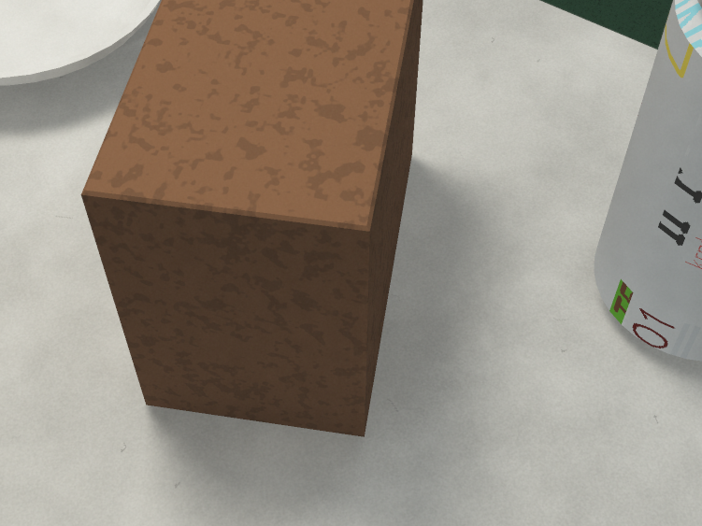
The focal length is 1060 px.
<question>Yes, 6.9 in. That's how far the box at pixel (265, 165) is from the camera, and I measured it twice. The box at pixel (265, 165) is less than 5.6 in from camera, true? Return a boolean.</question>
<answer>false</answer>
